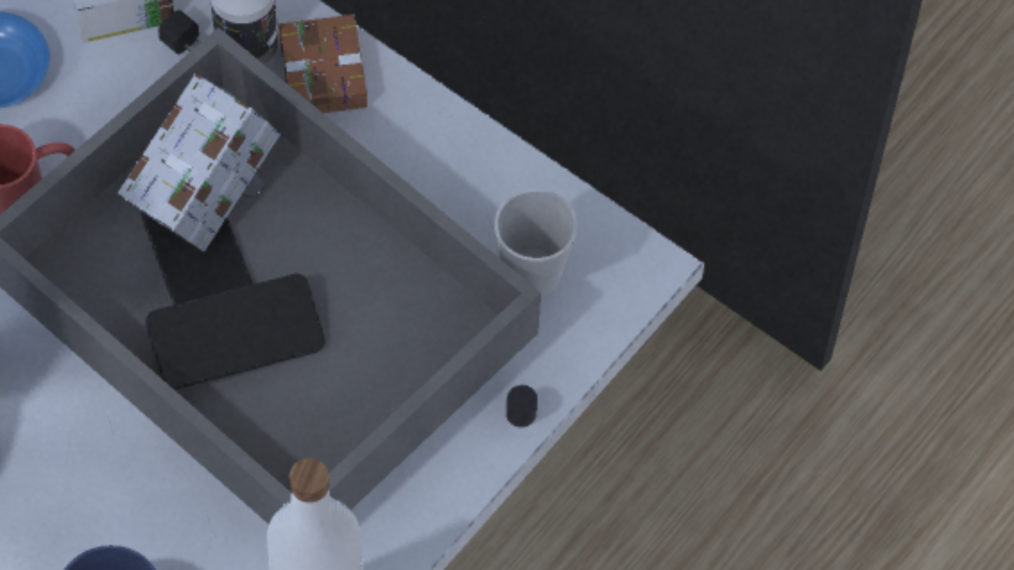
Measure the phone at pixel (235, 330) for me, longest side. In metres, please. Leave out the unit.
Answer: 0.15
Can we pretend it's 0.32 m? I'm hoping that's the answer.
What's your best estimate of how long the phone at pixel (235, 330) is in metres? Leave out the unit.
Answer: 0.15
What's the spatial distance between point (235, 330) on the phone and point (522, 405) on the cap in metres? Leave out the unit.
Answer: 0.26
